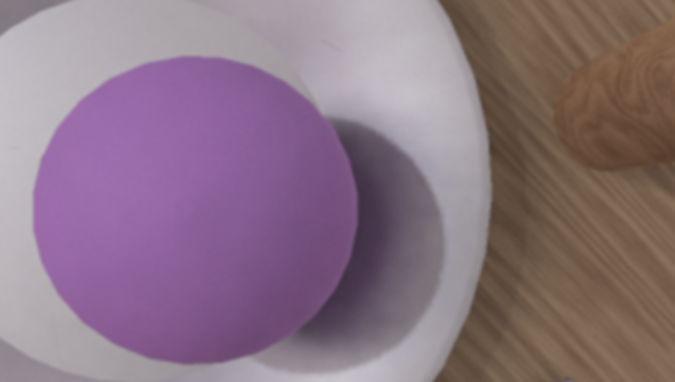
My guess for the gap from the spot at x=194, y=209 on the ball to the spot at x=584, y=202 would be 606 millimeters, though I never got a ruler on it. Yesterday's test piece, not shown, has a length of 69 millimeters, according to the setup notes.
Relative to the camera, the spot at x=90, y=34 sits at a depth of 213 millimeters.
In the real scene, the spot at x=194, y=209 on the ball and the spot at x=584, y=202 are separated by 125 millimeters, point to point.
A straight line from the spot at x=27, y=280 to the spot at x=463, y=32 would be 132 millimeters long.
